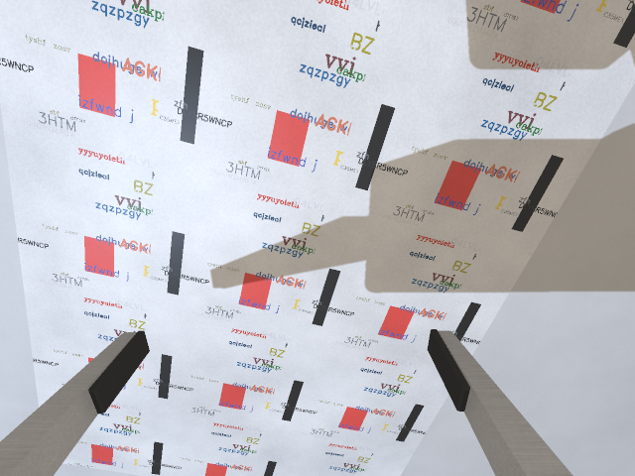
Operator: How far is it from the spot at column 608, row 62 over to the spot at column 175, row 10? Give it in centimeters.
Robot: 14.3
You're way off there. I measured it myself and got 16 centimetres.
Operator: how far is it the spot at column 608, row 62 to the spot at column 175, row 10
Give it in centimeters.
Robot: 16
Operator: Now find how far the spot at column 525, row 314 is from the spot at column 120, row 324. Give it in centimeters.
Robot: 21.2
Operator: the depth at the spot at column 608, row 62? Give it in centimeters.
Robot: 10.9
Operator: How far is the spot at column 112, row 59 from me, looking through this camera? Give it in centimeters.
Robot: 10.9
